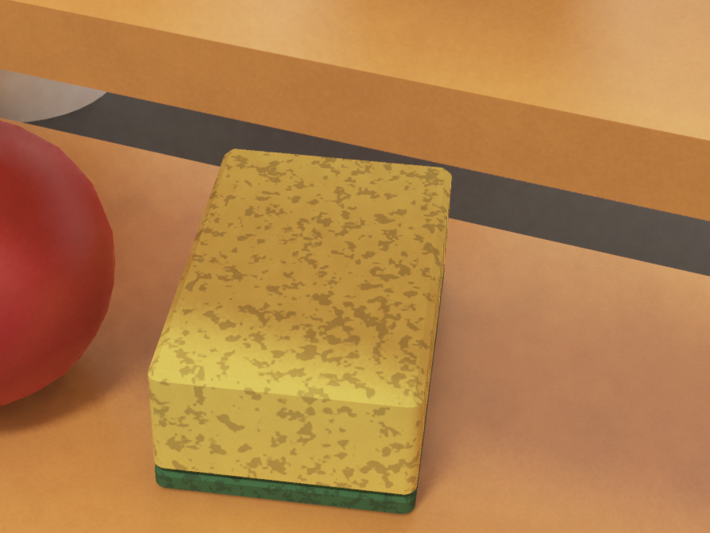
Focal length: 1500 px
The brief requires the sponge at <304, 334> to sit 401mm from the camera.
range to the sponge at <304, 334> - 371mm
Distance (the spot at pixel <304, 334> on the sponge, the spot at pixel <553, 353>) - 90mm
